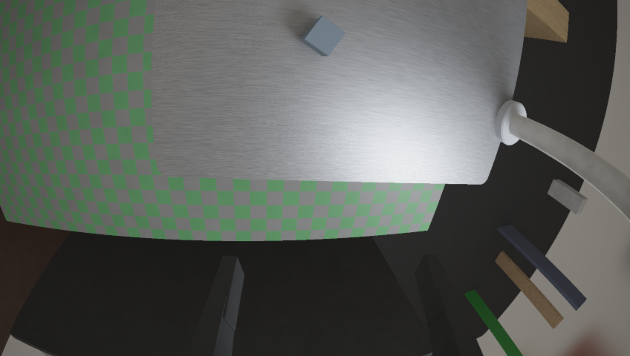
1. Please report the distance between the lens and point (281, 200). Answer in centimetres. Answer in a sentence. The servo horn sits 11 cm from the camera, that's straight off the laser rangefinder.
The depth is 38.5 cm.
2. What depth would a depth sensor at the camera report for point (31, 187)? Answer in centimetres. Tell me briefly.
About 26.7 cm.
